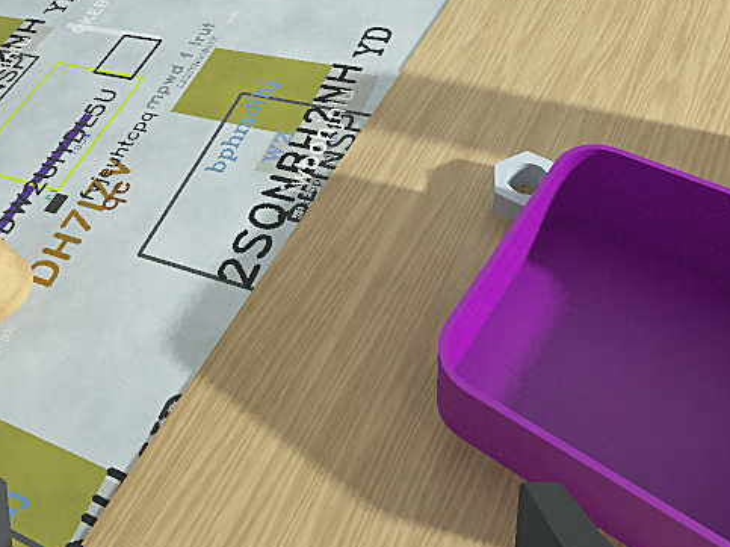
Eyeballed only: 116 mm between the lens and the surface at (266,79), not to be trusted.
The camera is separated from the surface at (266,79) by 453 mm.
